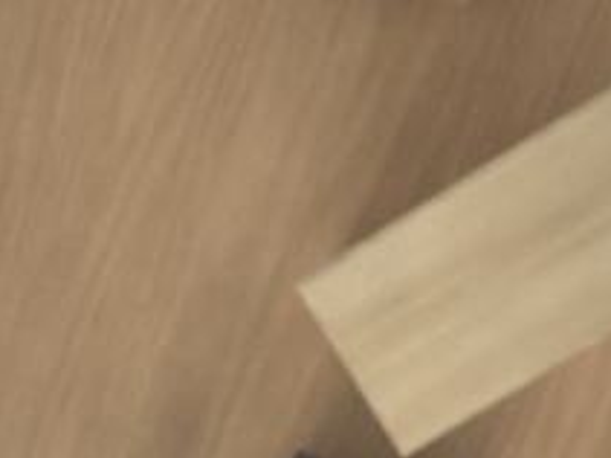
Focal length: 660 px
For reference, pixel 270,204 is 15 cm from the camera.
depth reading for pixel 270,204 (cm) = 15
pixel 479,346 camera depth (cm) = 10
